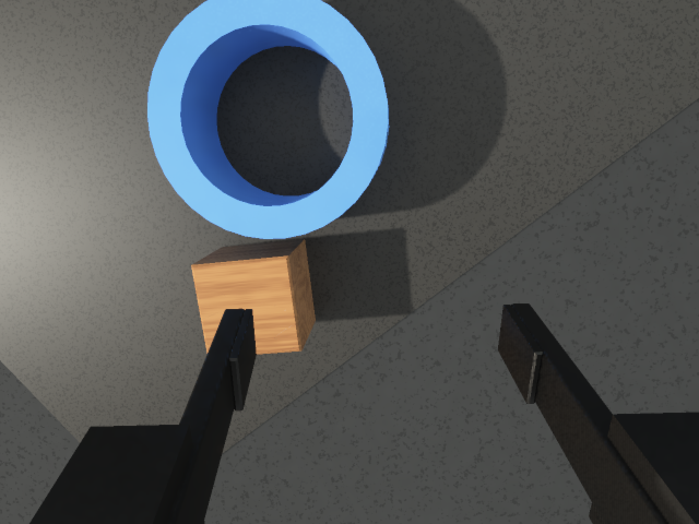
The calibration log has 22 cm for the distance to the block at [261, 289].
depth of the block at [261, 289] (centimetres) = 22
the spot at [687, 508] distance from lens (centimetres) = 5.8
